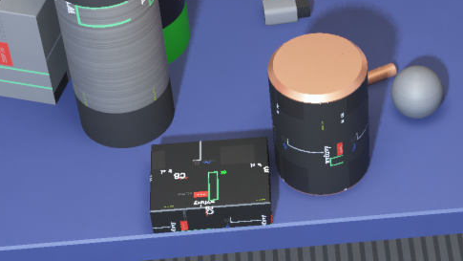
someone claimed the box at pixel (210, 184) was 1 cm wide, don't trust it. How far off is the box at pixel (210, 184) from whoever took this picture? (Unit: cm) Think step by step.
Real span: about 9.0 cm
Edges: (150, 189), (269, 180)
Span in the image = sqrt((269 - 150)^2 + (189 - 180)^2) = 119 px
Focal length: about 1530 px
Depth = focal length * real span / span in the image = 1530 * 9.0 / 119 = 115.7 cm
